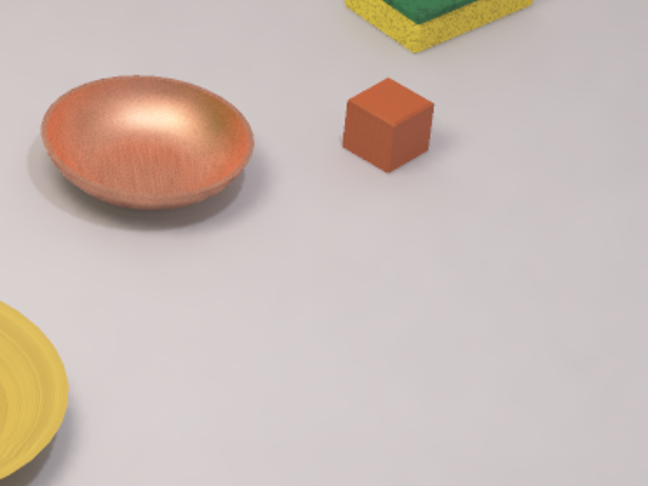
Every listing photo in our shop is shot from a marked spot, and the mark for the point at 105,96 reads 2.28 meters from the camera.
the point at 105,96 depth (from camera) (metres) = 2.28
